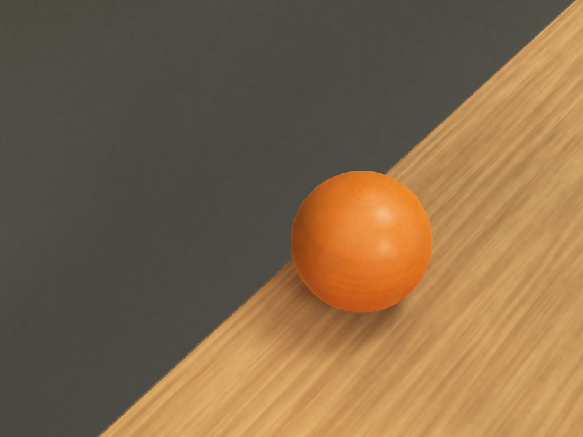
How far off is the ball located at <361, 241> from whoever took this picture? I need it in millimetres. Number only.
403
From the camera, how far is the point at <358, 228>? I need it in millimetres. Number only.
404
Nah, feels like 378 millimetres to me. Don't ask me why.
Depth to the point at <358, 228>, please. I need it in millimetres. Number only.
404
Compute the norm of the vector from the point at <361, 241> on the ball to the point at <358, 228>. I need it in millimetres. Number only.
6
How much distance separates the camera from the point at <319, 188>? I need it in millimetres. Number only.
426
